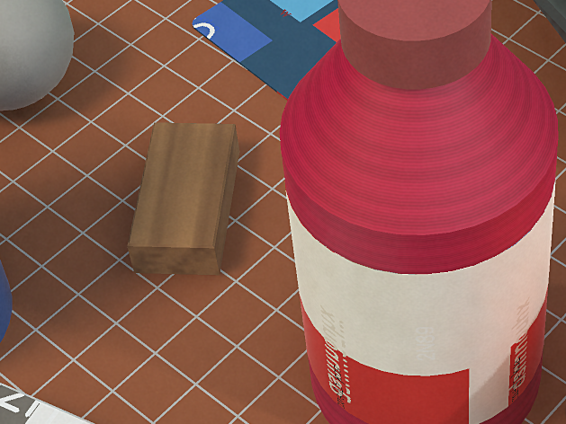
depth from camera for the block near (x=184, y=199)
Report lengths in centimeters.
I'd say 41.8 centimetres.
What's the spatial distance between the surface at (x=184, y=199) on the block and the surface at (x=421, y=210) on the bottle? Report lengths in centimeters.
~12.8 centimetres
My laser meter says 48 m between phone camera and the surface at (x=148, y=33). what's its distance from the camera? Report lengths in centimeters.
Roughly 48 centimetres. The 48 m figure must have the wrong number or unit.
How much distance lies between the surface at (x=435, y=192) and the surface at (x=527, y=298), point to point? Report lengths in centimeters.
roughly 4.9 centimetres
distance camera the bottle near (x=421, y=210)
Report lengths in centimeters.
Roughly 30.2 centimetres from the viewpoint.
